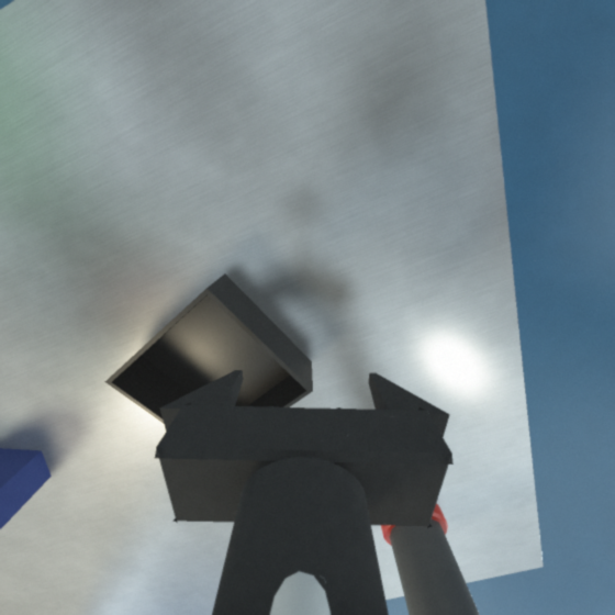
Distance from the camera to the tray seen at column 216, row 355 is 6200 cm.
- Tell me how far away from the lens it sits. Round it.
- It looks closer to 26 cm, so I'd double-check that 6200 cm.
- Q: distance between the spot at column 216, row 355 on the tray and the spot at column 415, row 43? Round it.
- ~30 cm
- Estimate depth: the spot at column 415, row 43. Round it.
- Its depth is about 17 cm.
